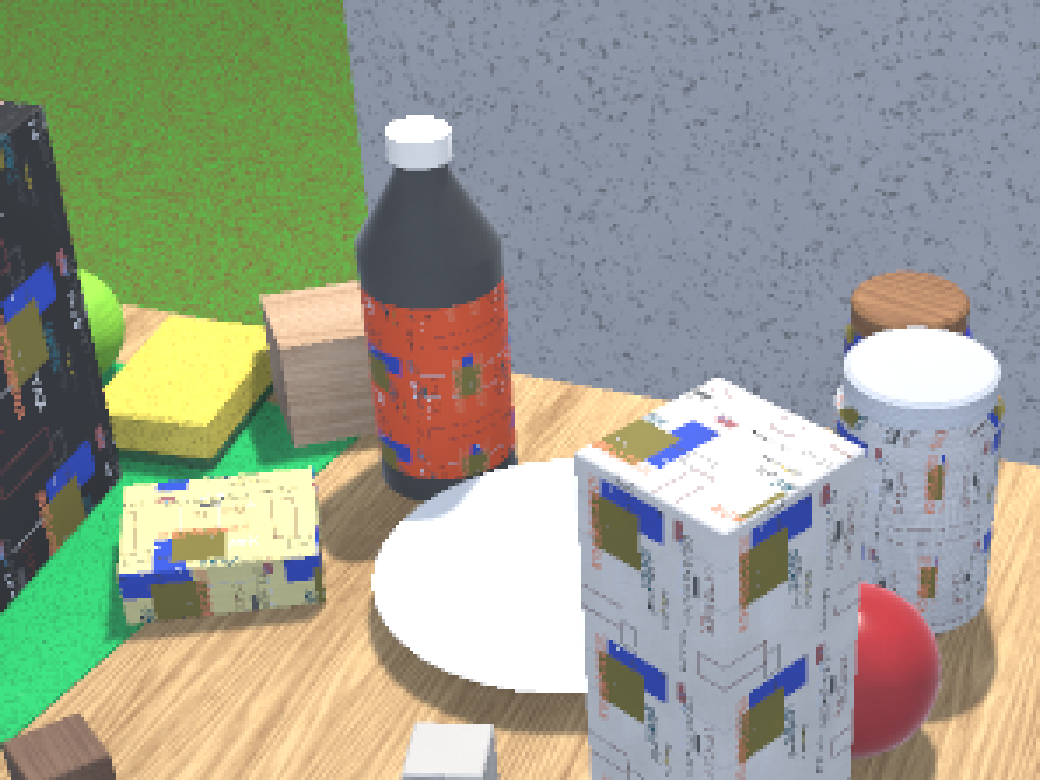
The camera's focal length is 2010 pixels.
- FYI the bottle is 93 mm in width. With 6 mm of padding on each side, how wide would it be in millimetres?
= 105
